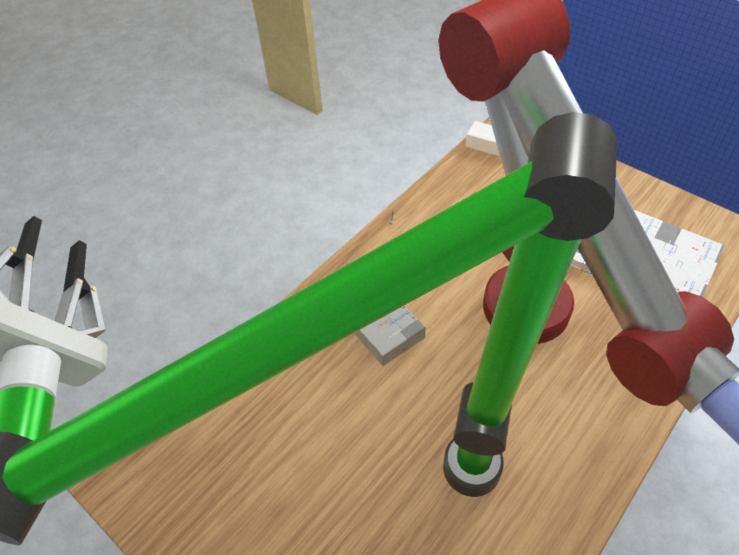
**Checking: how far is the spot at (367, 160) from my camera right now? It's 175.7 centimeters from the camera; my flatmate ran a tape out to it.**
175.7 centimeters

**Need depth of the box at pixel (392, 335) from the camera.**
64.1 centimeters

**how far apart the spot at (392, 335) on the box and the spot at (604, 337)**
22.5 centimeters

